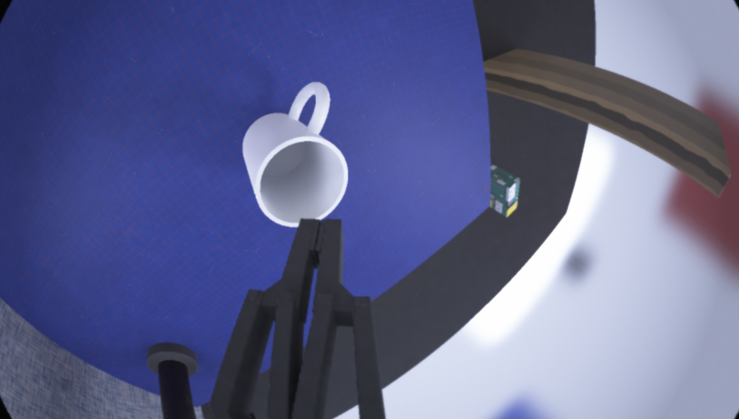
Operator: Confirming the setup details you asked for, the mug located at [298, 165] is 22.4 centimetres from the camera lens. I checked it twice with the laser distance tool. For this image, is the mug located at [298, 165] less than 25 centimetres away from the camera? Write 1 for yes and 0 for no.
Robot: 1
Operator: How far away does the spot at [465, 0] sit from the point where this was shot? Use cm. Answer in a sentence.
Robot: The depth is 21.9 centimetres.
